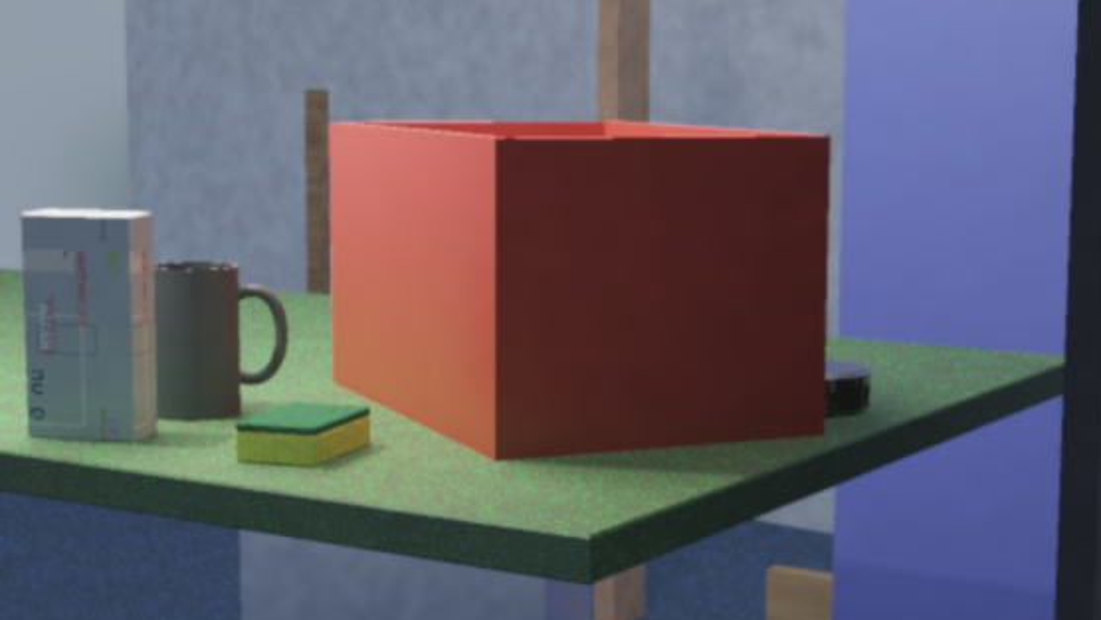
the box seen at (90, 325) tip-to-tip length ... 0.16 meters
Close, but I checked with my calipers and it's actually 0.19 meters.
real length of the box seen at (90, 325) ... 0.19 meters
